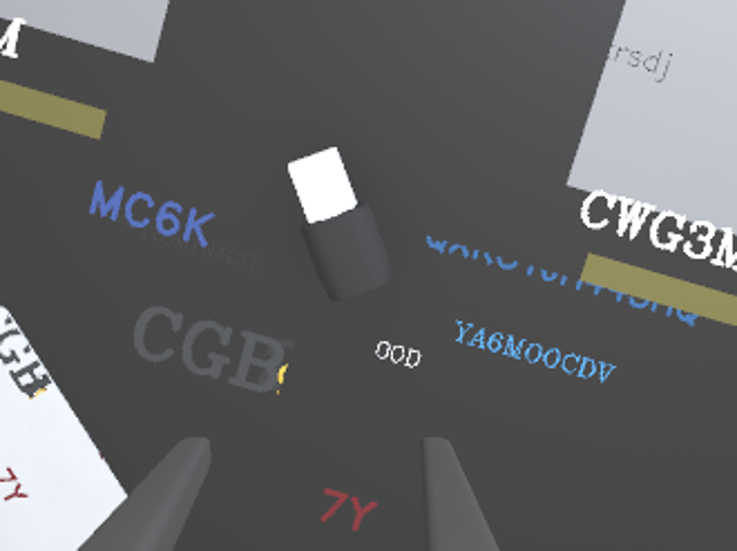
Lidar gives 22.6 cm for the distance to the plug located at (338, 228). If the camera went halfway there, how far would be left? 11.3 cm
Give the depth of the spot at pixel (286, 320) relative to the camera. 25 cm
